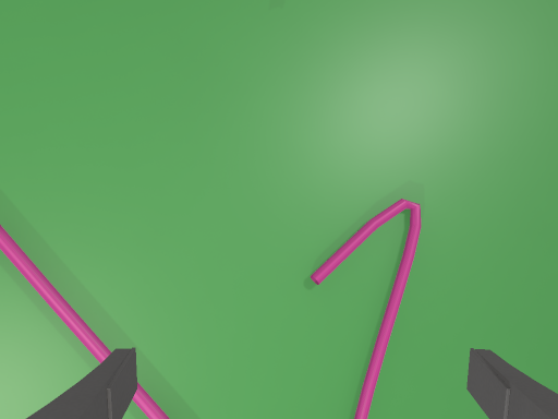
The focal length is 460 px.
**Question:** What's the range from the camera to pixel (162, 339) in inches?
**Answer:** 7.9 in.

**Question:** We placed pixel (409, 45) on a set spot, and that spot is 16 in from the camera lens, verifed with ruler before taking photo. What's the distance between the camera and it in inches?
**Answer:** 16 in.

